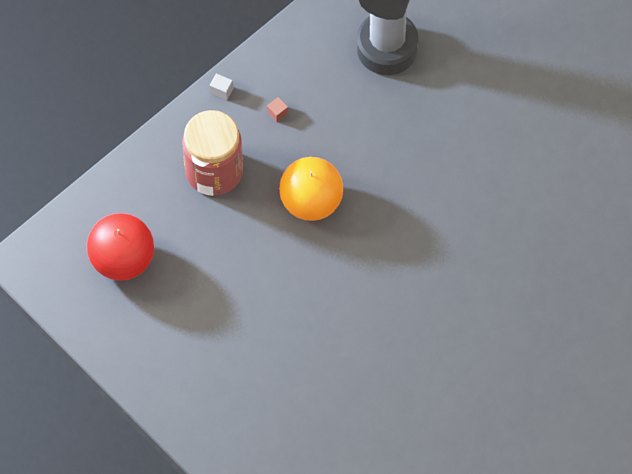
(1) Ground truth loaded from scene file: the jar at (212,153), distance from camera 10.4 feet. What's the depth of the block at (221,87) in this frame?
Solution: 10.7 feet
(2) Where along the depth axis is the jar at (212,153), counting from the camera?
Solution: 10.4 feet
